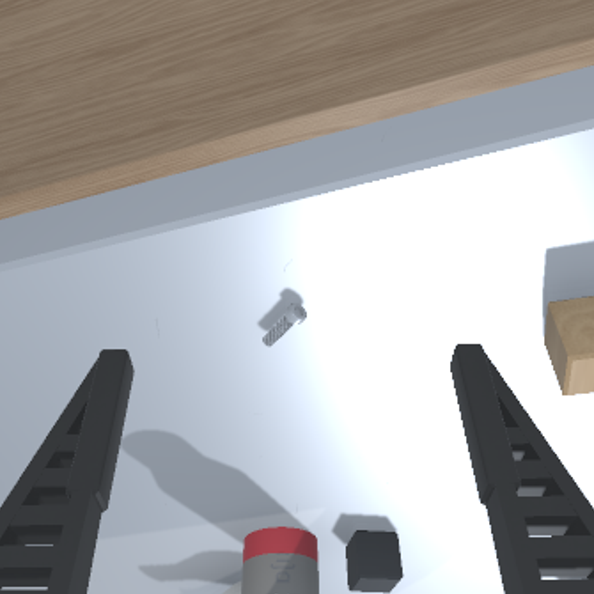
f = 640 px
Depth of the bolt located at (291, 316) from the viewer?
Approximately 24 centimeters.

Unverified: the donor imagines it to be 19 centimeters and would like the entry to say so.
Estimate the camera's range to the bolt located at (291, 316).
Approximately 24 centimeters.

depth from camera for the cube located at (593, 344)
Approximately 23 centimeters.

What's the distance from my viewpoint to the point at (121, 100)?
Approximately 94 centimeters.

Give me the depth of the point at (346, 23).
Approximately 85 centimeters.

